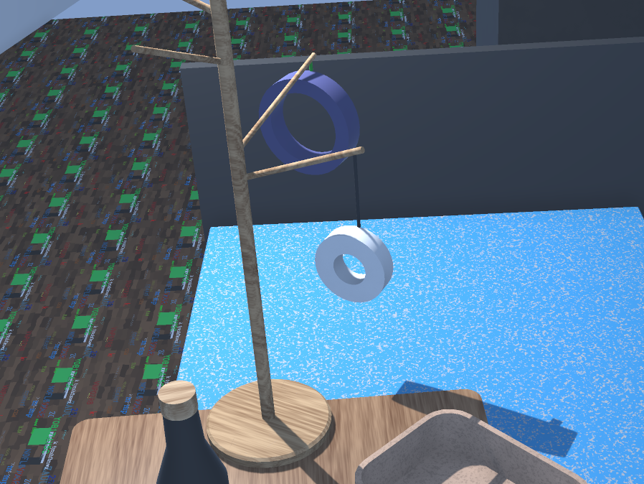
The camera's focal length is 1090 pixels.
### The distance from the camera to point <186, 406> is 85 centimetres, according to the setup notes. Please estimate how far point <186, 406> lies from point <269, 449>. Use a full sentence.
Between point <186, 406> and point <269, 449>, the distance is 28.2 centimetres.

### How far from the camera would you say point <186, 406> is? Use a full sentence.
Along the camera's viewing axis, point <186, 406> is 85 centimetres out.

